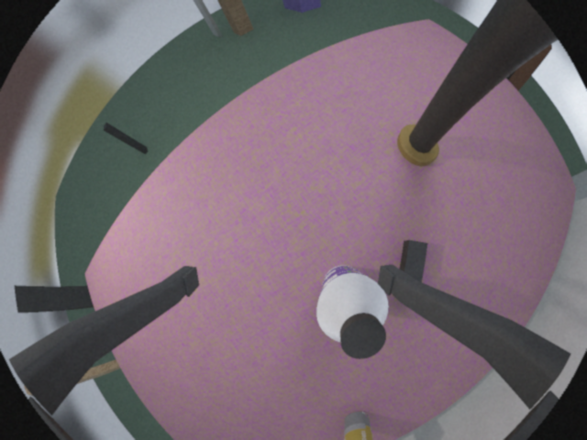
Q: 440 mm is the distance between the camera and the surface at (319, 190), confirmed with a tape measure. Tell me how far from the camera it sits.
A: No need to estimate: it's 440 mm.
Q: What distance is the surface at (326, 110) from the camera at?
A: Depth: 472 mm.
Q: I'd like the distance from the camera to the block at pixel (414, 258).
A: The camera is 347 mm from the block at pixel (414, 258).
